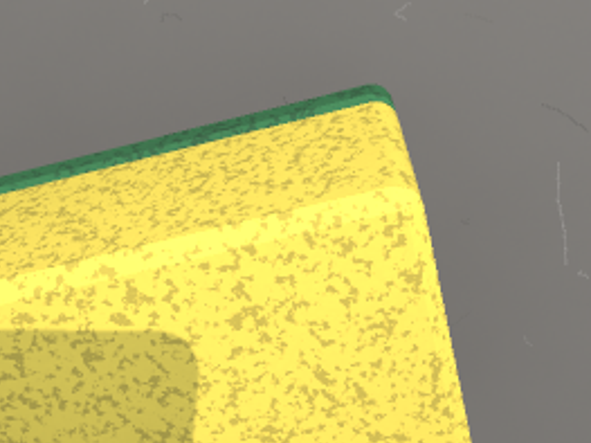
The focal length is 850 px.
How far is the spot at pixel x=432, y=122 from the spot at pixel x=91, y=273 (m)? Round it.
0.06

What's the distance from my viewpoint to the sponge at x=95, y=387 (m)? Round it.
0.1

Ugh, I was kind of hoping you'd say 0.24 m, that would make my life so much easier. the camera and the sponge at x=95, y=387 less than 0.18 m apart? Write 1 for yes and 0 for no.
1

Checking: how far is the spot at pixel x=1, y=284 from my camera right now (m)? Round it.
0.1

